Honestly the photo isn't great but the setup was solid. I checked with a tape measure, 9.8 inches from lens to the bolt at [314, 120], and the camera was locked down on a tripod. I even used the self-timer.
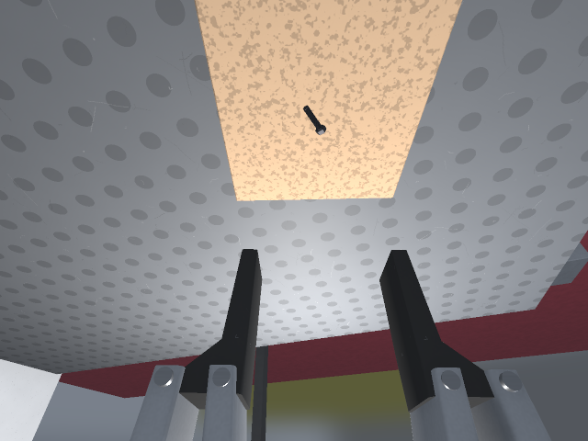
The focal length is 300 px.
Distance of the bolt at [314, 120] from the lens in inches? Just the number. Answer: 9.8
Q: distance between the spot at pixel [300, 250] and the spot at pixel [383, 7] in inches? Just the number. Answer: 12.7
